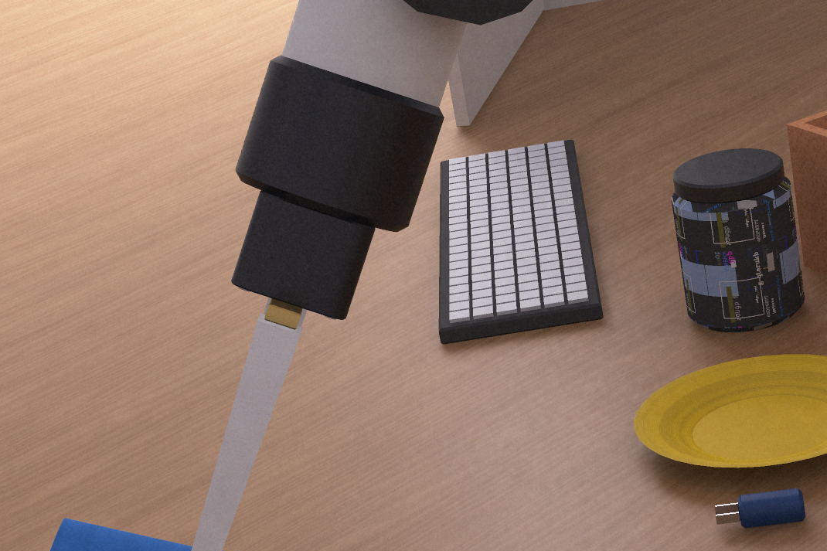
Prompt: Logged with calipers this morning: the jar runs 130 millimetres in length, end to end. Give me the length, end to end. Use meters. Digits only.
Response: 0.13

